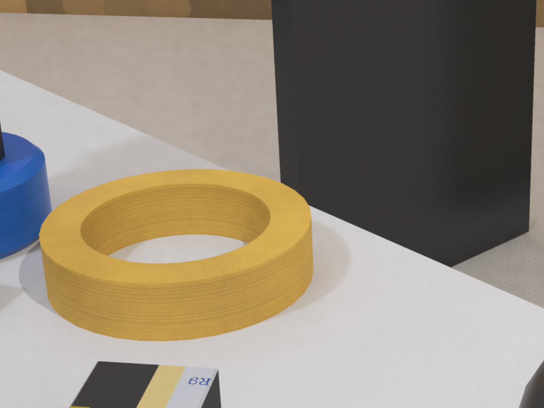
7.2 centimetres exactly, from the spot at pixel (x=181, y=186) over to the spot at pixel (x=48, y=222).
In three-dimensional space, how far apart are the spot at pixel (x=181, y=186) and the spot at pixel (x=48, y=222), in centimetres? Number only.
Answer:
7.2
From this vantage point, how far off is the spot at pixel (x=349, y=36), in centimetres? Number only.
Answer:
245.2
